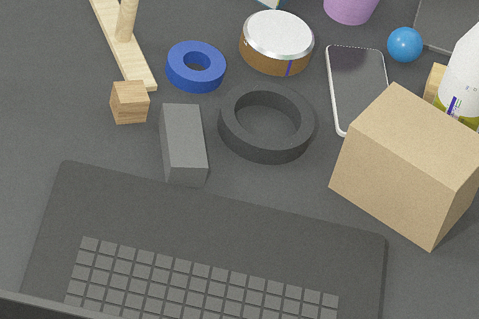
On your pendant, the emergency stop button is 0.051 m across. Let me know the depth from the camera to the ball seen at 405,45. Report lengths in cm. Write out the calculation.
True size: about 4.1 cm
Edge pixels: (392, 32), (417, 56)
Apparent size = sqrt((417 - 392)^2 + (56 - 32)^2) = 35 px
Focal length: about 1550 px
Distance from the camera = focal length * true size / apparent size = 1550 * 4.1 / 35 = 181.6 cm
